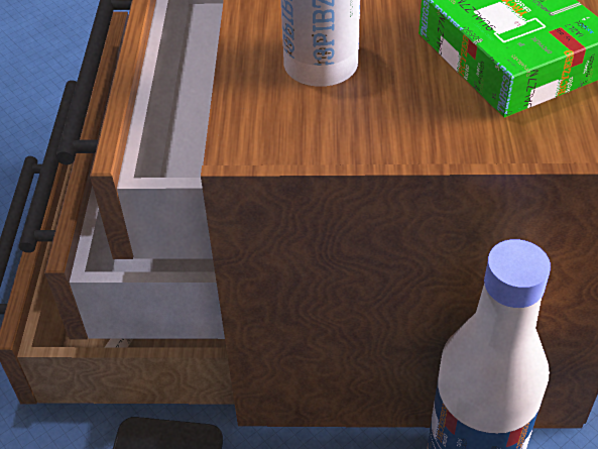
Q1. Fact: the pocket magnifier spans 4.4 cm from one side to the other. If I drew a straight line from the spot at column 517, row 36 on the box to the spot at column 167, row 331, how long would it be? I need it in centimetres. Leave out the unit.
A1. 28.4

